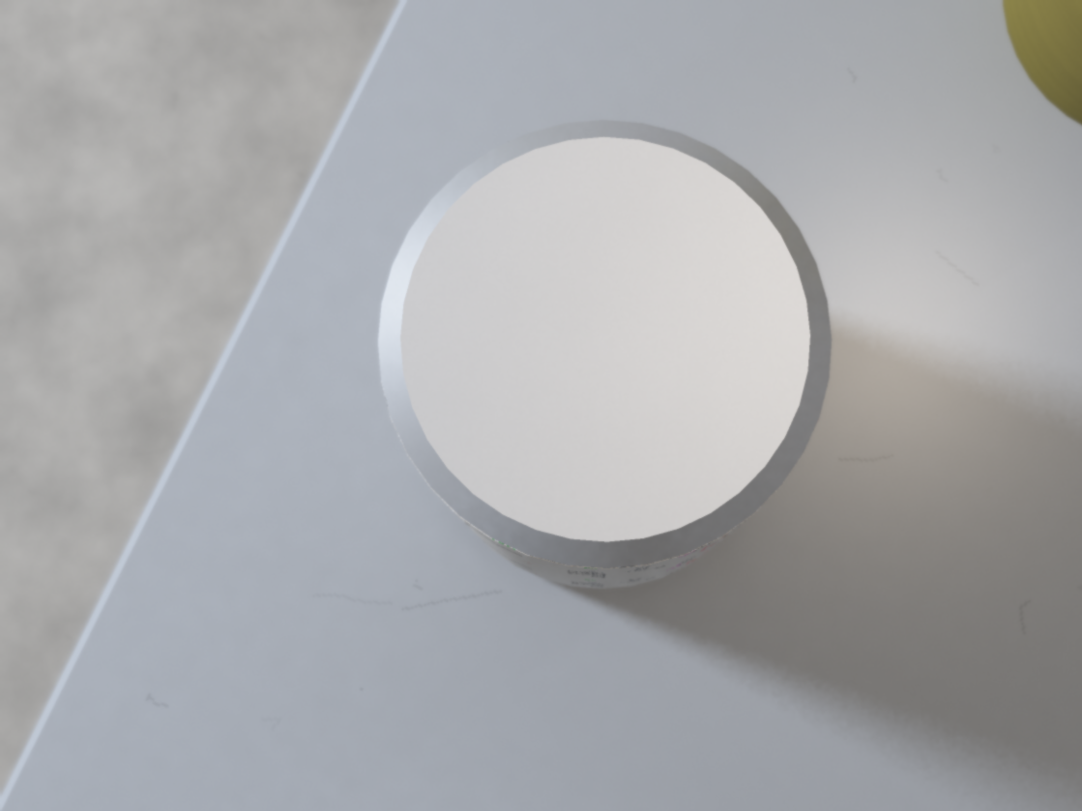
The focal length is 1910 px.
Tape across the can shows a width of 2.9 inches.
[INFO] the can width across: 2.9 inches
